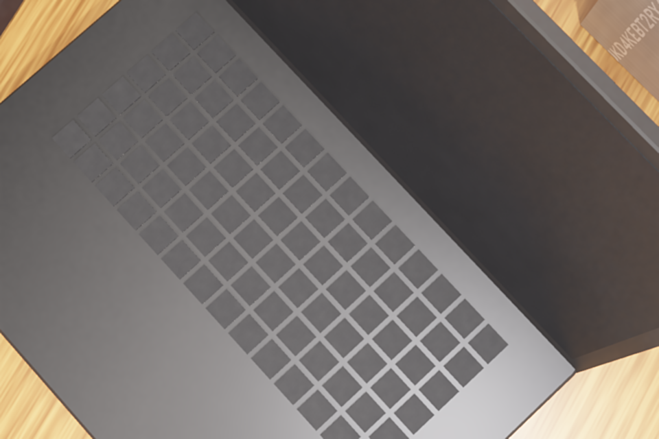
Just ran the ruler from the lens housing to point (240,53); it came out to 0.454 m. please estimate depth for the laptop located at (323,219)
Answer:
0.442 m.
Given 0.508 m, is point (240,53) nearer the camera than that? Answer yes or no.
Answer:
Yes.
